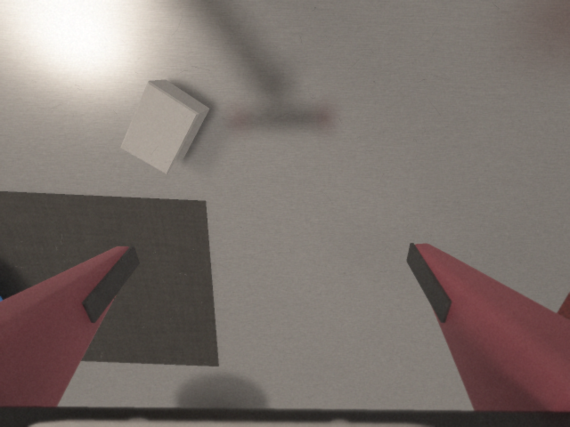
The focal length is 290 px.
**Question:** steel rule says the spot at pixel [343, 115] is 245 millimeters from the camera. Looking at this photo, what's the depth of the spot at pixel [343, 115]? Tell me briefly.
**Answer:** In camera coordinates, the spot at pixel [343, 115] has a depth of 245 millimeters.

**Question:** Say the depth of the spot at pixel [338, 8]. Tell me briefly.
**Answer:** Relative to the camera, the spot at pixel [338, 8] sits at a depth of 212 millimeters.

